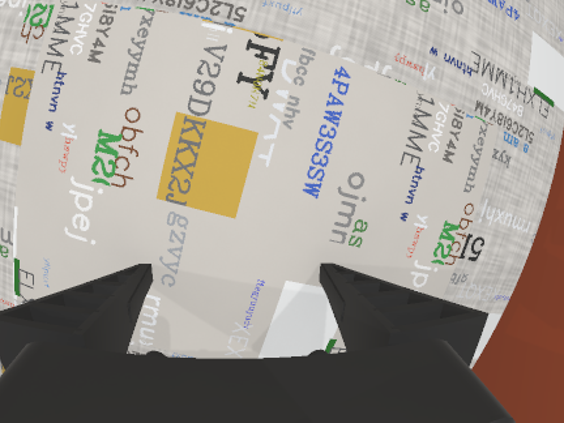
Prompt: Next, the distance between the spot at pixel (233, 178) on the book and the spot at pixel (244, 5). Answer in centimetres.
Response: 8

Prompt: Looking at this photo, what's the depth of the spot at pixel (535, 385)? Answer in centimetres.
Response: 37.2

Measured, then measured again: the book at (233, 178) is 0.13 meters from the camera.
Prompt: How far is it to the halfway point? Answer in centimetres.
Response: 6.5

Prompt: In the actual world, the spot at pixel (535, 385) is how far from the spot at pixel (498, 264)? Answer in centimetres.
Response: 41.3

